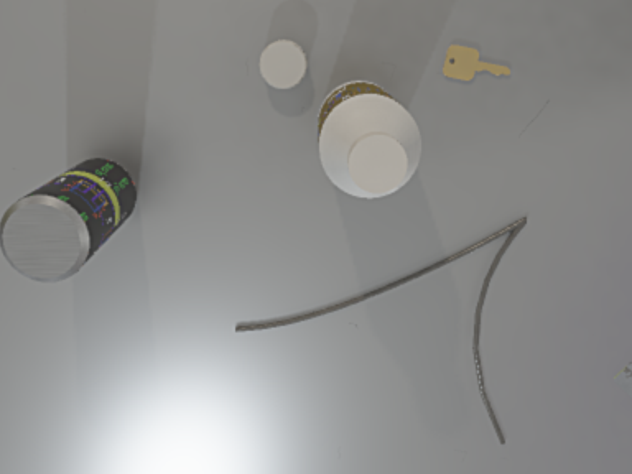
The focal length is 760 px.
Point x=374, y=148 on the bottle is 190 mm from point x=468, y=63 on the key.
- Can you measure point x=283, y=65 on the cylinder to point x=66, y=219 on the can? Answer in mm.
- Around 183 mm
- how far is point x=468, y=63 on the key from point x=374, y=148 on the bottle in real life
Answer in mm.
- 190 mm
